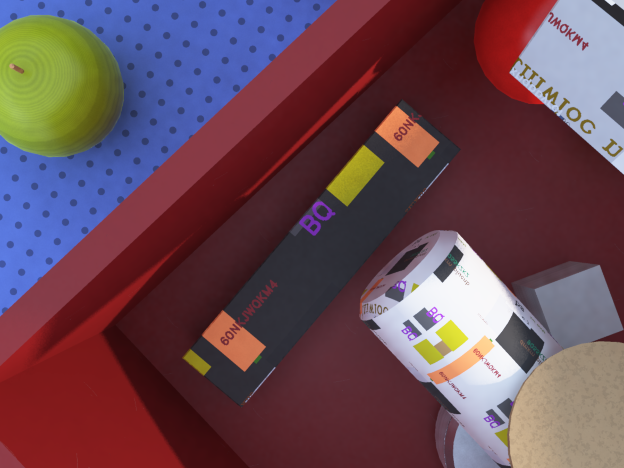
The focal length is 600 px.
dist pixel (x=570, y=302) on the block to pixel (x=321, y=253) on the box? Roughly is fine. It's about 14 cm.
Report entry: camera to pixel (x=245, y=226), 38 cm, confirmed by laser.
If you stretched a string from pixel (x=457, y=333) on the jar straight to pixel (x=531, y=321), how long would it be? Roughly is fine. I get 4 cm.
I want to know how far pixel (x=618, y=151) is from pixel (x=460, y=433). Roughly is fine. It comes to 20 cm.
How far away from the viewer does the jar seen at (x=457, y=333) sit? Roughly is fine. Depth: 27 cm.
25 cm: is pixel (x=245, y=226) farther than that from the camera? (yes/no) yes
